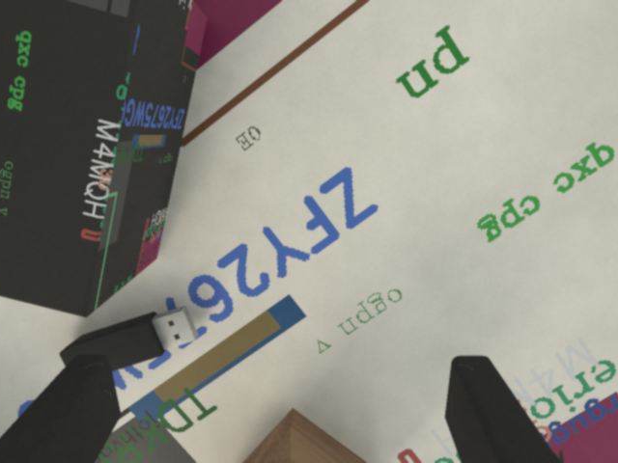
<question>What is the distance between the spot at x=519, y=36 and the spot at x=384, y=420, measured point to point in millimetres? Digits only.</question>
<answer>142</answer>
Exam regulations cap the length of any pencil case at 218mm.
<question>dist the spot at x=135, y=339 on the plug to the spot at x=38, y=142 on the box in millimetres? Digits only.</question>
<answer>80</answer>
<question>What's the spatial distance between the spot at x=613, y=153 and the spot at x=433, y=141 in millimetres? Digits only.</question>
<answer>60</answer>
